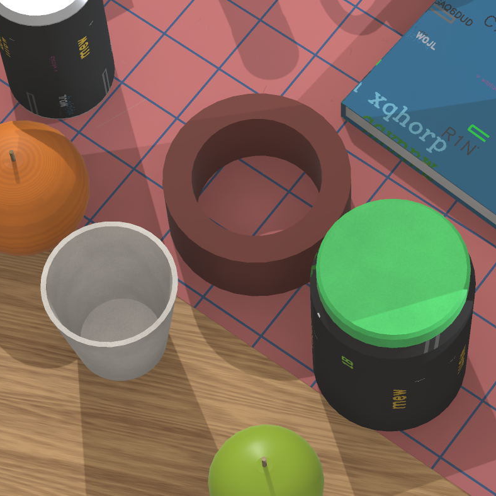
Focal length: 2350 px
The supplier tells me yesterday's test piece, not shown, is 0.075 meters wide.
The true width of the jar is 0.09 meters.
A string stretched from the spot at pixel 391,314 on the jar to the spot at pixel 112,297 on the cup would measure 0.22 meters.
